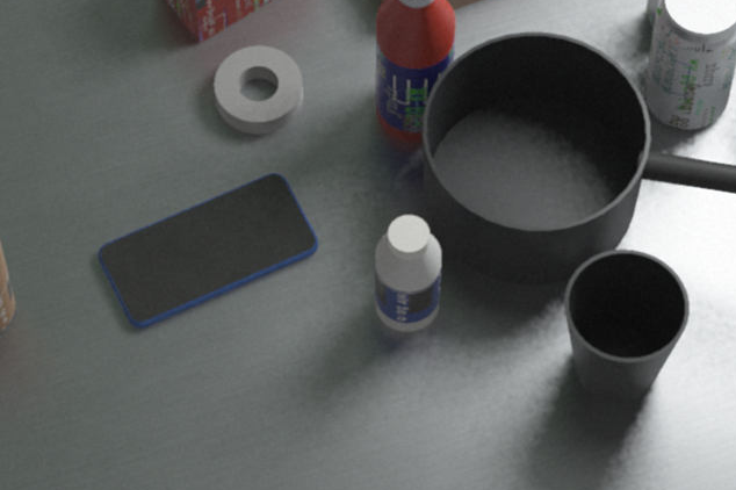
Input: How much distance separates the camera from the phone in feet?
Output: Roughly 7.2 ft.
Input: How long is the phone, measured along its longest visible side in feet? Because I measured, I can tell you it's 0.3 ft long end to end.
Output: 0.3 ft.
